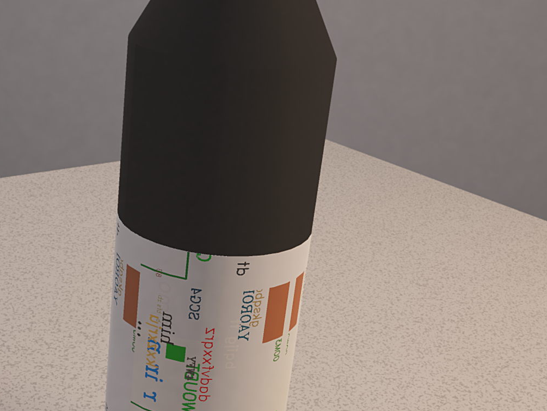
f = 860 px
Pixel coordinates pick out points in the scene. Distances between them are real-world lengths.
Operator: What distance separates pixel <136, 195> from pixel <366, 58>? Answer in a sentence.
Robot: The straight-line distance between pixel <136, 195> and pixel <366, 58> is 2581 millimeters.
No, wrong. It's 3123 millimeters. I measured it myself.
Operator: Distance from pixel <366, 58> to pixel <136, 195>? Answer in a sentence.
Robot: Between pixel <136, 195> and pixel <366, 58>, the distance is 3123 millimeters.
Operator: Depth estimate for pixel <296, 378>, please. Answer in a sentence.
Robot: The distance from the camera to pixel <296, 378> is 682 millimeters.
